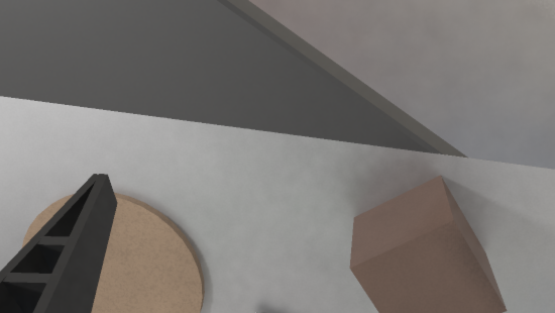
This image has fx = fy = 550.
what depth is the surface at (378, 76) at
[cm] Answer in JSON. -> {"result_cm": 99.8}
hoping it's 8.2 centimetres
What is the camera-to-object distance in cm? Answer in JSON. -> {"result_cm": 99.8}
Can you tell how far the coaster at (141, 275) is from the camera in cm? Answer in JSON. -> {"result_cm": 26.2}
